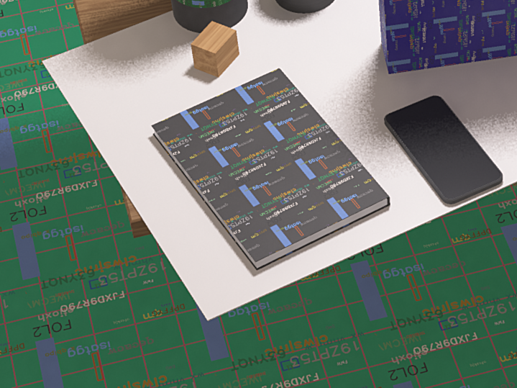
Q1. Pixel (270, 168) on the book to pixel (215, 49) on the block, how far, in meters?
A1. 0.18 metres

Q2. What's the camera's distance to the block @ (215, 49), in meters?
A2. 2.28 metres

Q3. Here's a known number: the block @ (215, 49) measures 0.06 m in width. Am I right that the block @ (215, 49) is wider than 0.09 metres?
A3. no

